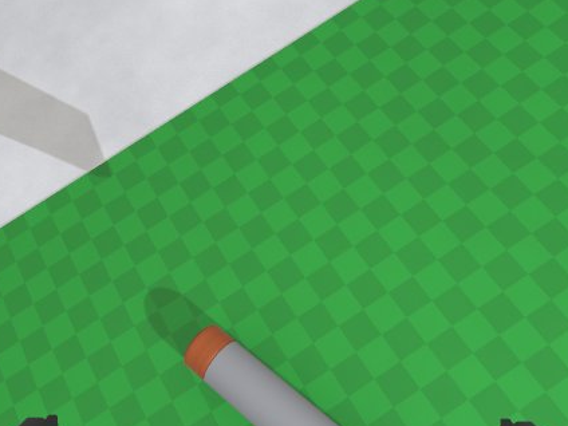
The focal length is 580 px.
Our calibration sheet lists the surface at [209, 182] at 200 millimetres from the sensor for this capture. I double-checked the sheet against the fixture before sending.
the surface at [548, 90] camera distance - 192 millimetres
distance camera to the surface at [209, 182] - 200 millimetres
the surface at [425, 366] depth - 166 millimetres
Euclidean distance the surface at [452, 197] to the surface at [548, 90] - 50 millimetres
